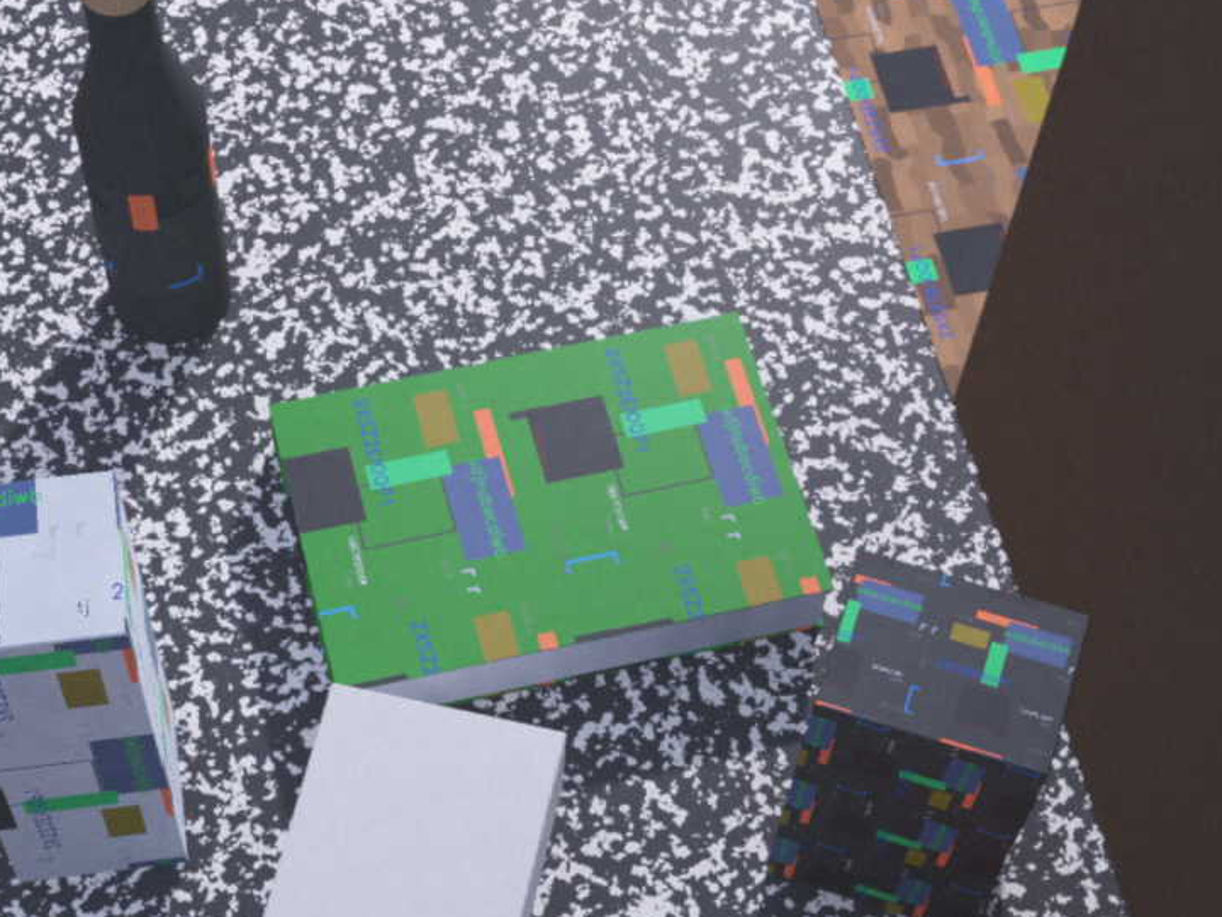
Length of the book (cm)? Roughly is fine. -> 23 cm.
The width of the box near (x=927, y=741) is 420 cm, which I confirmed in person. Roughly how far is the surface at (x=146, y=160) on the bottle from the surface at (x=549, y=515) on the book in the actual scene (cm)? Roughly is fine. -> 24 cm.
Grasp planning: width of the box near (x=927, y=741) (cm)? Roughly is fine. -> That 420 cm doesn't fit this picture. I'd estimate 9 cm.
